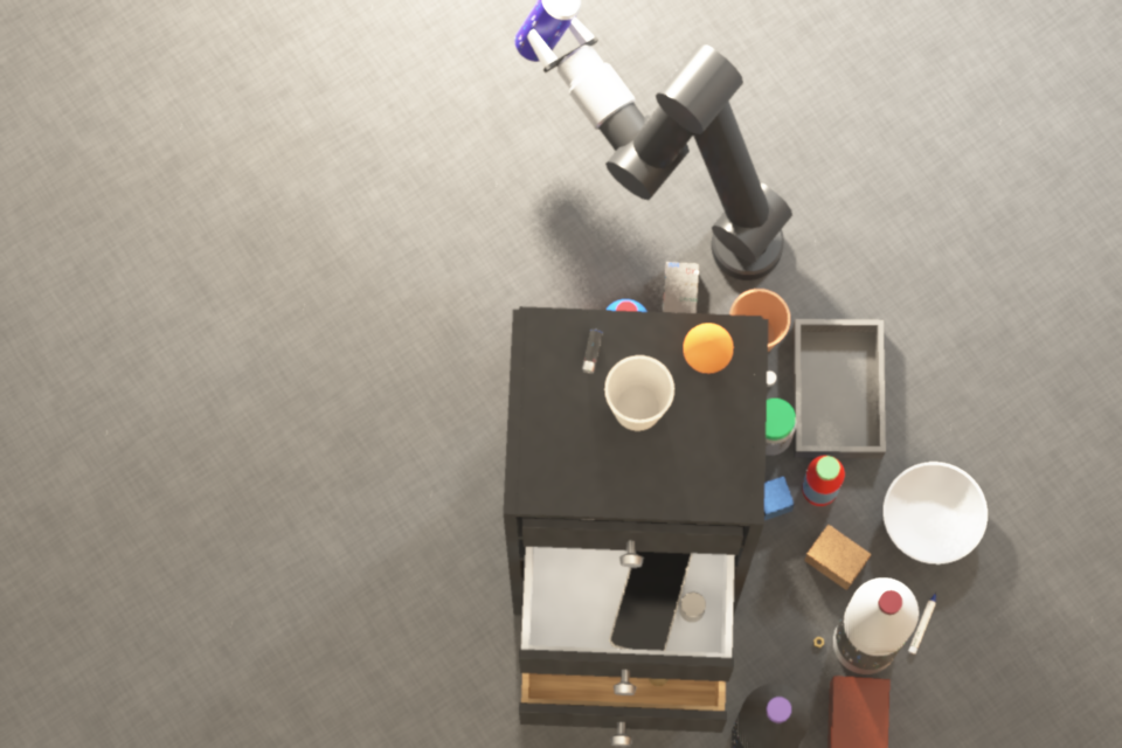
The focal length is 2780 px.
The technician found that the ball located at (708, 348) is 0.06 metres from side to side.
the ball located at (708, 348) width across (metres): 0.06
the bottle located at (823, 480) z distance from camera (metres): 4.11
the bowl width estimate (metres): 0.15
